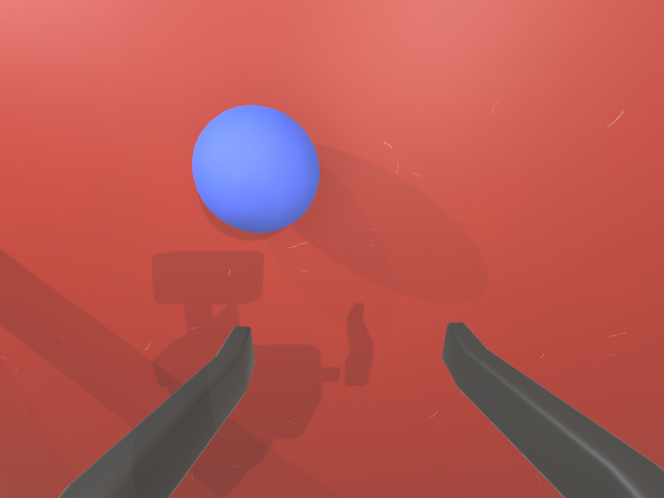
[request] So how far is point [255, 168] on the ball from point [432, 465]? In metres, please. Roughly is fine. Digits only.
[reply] 0.34
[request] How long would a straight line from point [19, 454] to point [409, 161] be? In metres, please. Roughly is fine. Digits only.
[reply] 0.49
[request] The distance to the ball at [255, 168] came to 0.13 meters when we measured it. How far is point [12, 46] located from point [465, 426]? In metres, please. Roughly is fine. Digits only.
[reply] 0.43
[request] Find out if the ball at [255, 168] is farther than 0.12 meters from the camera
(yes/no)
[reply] yes
